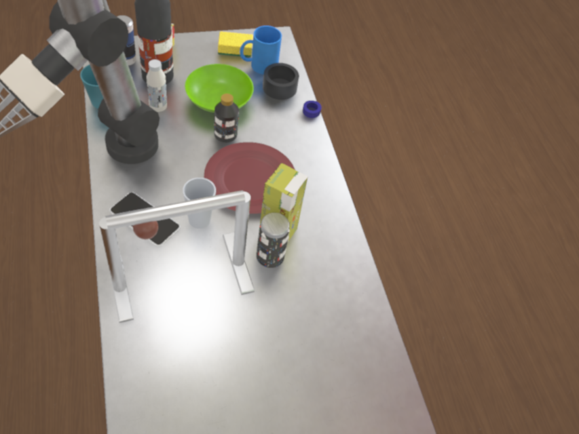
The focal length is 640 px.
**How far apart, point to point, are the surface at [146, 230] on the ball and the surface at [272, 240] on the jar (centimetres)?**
27.9cm

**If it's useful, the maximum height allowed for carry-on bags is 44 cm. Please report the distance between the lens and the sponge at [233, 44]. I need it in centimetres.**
183.6cm

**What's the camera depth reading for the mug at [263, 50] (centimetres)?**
175.8cm

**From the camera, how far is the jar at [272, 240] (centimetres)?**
135cm

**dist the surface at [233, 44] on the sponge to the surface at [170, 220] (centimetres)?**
62.7cm

